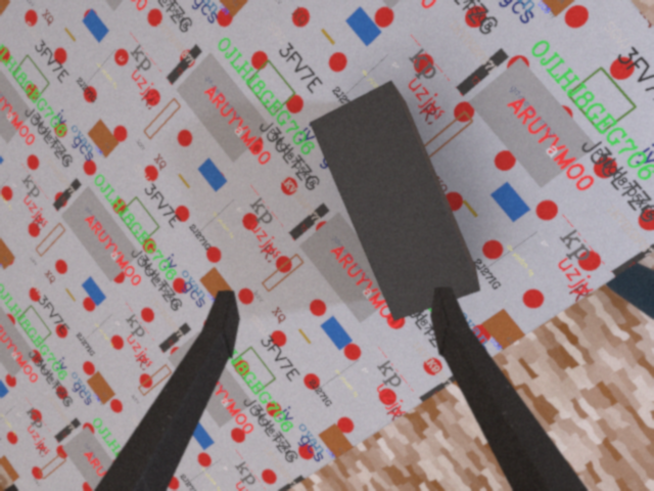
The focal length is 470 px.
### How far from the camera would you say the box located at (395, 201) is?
That's 0.332 m.

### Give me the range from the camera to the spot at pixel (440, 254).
0.328 m, roughly.

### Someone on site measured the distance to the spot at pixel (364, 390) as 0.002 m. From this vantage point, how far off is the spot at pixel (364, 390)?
Roughly 0.455 m. The 0.002 m figure must have the wrong number or unit.

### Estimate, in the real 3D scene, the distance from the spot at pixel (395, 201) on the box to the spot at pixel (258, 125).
Approximately 0.183 m.

